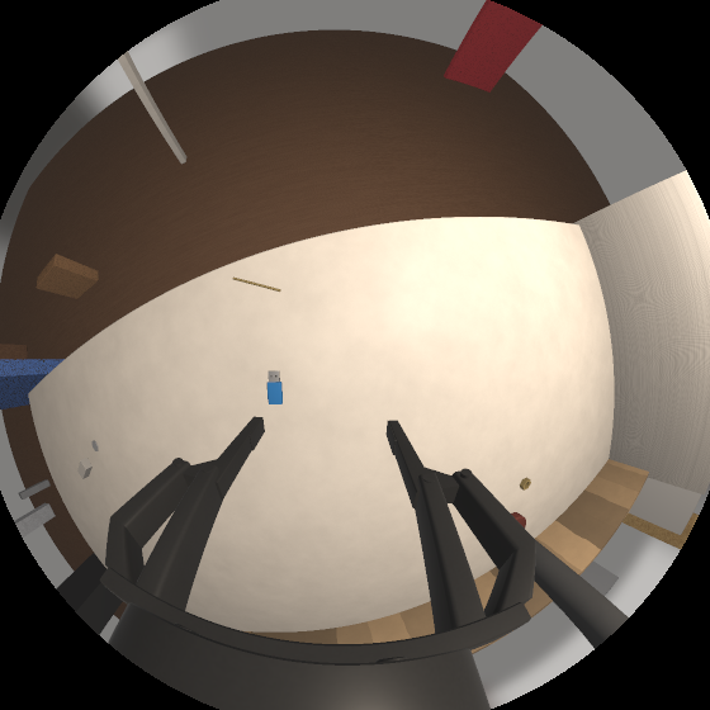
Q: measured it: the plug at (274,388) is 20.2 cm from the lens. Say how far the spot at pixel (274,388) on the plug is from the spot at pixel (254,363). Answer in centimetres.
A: about 3.1 cm
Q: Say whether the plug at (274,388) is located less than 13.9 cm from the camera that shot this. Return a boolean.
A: false
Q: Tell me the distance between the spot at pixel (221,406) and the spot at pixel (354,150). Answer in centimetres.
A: about 112.9 cm
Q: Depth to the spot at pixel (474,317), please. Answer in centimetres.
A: about 23.7 cm
